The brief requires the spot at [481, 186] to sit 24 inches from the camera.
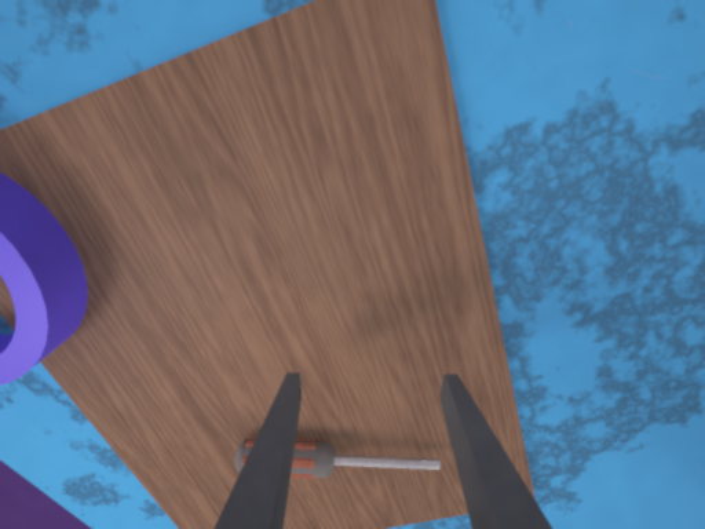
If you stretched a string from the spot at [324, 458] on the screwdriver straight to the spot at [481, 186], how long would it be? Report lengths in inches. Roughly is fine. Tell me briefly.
approx 6 inches
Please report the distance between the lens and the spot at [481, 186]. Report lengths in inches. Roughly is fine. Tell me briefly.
Looks like 6 inches.
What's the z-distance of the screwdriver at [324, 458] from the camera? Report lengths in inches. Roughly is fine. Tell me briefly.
Roughly 8 inches from the viewpoint.
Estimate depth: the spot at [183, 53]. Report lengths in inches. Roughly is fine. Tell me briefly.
About 5 inches from the camera.
